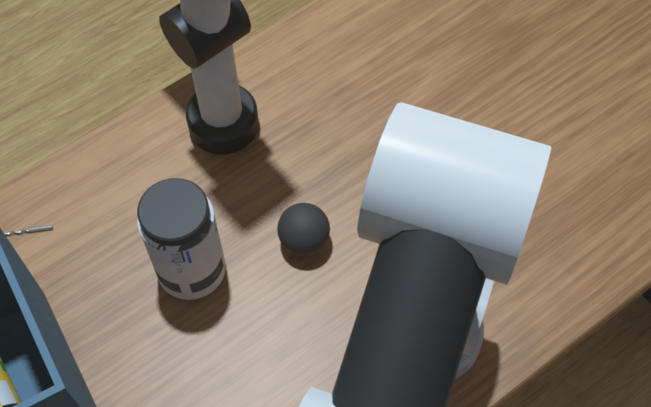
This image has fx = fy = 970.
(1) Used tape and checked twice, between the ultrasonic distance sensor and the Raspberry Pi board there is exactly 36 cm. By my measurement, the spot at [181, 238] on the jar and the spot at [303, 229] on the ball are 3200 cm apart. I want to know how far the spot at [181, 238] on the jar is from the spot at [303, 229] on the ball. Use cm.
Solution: 3200 cm can't be right. It looks like about 15 cm.
